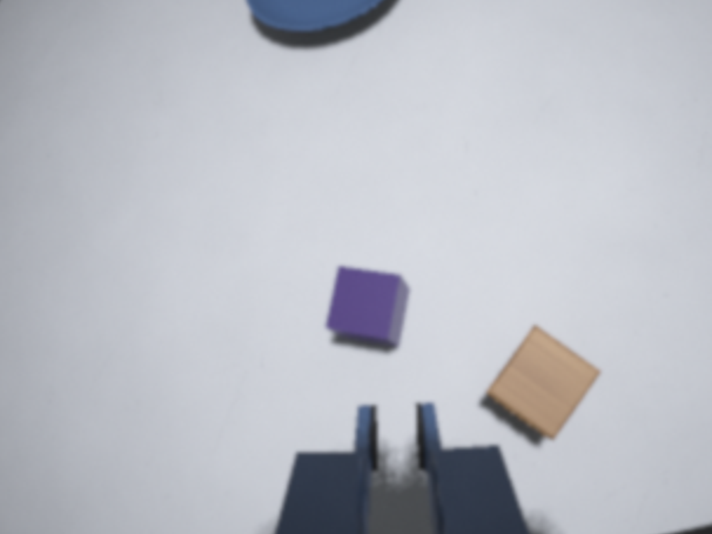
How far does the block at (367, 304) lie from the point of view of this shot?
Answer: about 21.5 cm
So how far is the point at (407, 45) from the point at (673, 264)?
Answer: about 17.7 cm
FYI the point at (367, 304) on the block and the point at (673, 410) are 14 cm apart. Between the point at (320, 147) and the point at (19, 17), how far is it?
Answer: about 36.1 cm
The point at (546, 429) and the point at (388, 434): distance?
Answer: about 7.2 cm
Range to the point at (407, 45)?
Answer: about 27.5 cm
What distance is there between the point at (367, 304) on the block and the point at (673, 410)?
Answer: 14 cm
